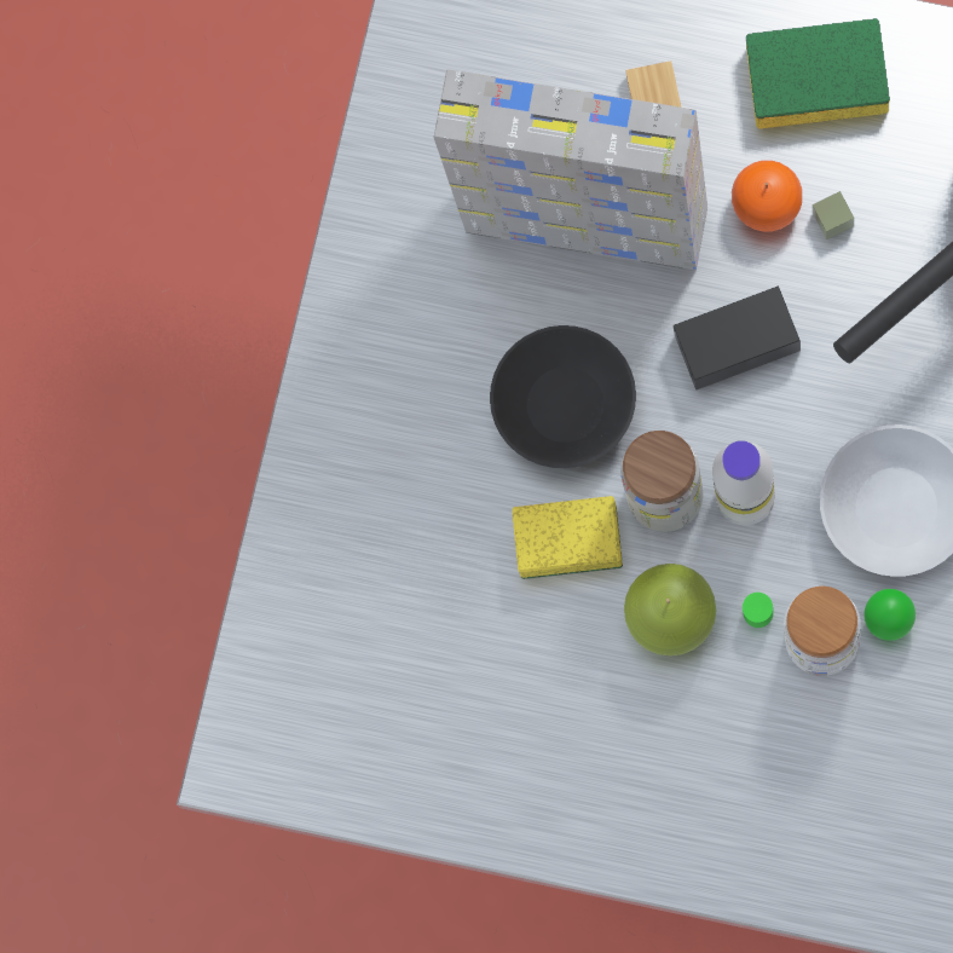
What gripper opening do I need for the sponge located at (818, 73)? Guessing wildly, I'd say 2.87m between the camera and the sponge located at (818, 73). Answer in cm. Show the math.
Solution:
Depth ≈ 360.2 cm
Edge pixels: (751, 81), (884, 65)
Apparent size = √((884 - 751)² + (81 - 65)²) = 134 px
Focal length ≈ 4280 px
Real size = depth × apparent size / focal length = 360.2 × 134 / 4280 = 11.3 cm
